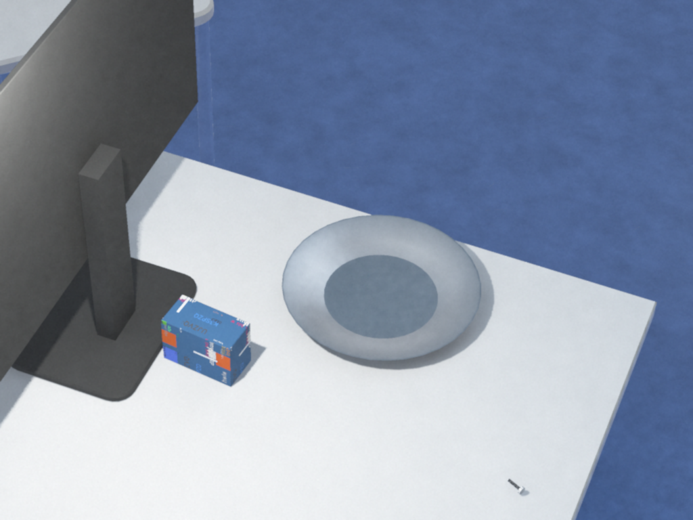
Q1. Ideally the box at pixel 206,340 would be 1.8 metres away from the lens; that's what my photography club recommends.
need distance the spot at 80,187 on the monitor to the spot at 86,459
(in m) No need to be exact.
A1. approximately 0.3 metres

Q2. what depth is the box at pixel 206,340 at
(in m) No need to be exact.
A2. approximately 2 metres

